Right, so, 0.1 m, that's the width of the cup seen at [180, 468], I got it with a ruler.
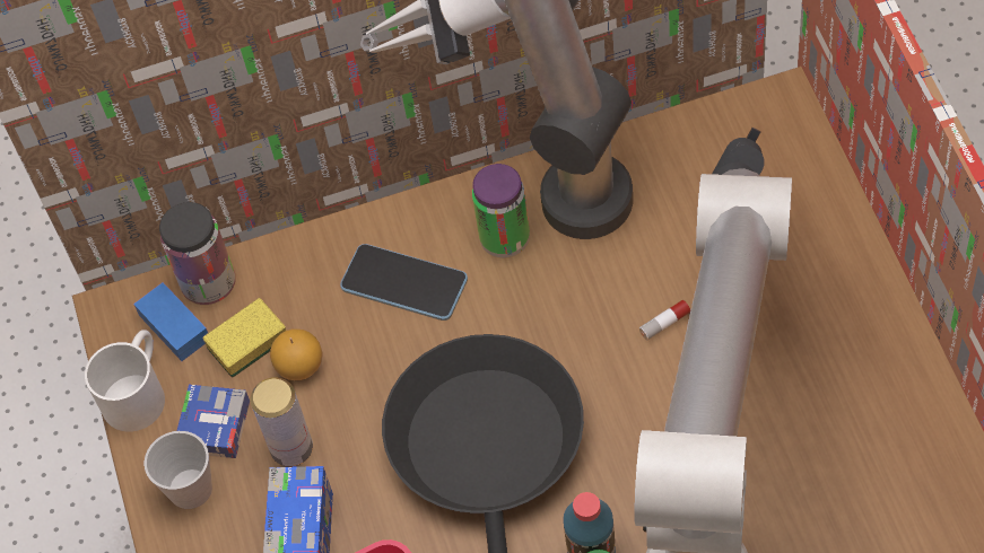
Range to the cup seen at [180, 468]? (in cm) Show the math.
Actual size: about 10.0 cm (given)
Edge pixels: (156, 439), (210, 494)
Apparent size = sqrt((210 - 156)^2 + (494 - 439)^2) = 77 px
Focal length: about 2050 px
Distance from the camera = focal length * actual size / apparent size = 2050 * 10.0 / 77 = 266.2 cm
